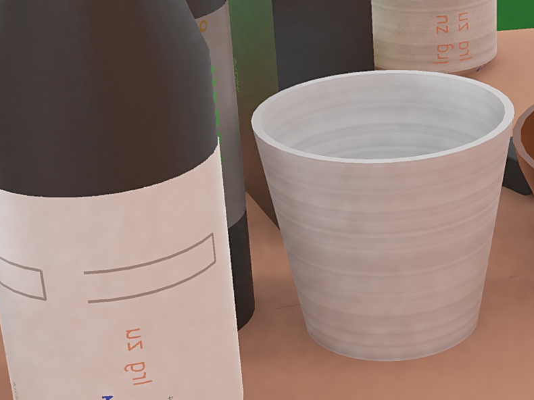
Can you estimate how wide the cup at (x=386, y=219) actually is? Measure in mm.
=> 75 mm
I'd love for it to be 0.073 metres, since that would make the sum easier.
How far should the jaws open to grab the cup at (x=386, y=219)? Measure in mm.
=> 75 mm
